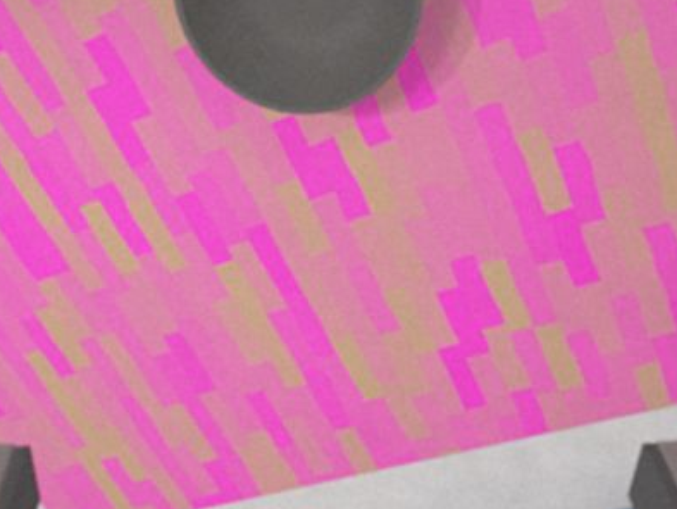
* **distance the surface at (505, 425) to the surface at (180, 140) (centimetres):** 23
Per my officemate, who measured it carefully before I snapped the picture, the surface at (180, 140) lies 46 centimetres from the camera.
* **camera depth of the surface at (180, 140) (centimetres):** 46
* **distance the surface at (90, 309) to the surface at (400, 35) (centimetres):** 24
